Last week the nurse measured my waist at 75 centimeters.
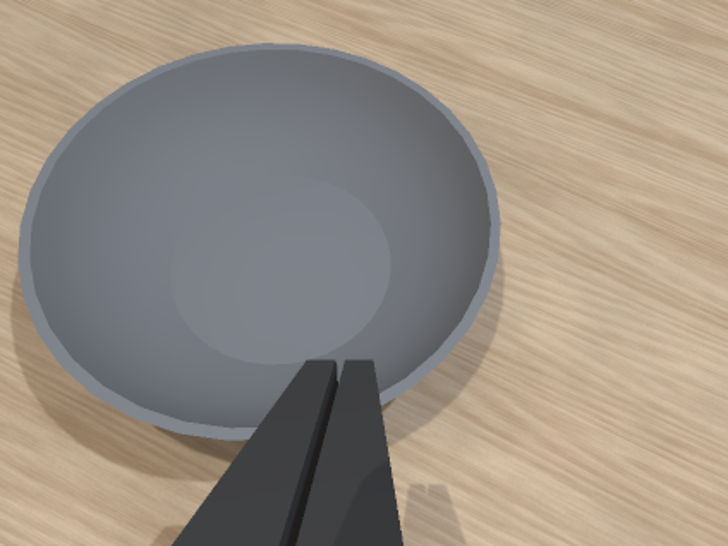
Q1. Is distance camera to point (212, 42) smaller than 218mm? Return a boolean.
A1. false

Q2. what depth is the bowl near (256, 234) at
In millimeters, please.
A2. 223

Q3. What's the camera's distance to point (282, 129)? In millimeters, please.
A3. 233

